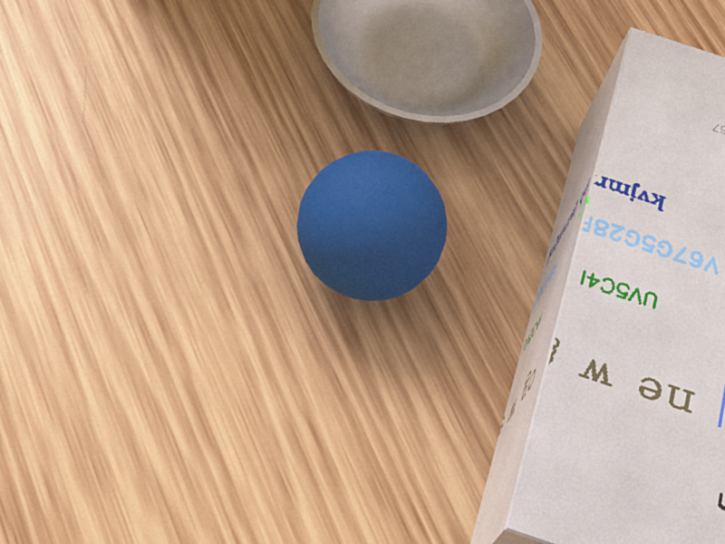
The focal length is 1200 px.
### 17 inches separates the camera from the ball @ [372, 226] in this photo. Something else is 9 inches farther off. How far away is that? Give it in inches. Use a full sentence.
That would be 26 inches.

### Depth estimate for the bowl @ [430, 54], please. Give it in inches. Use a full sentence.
The range from the camera to the bowl @ [430, 54] is 21 inches.

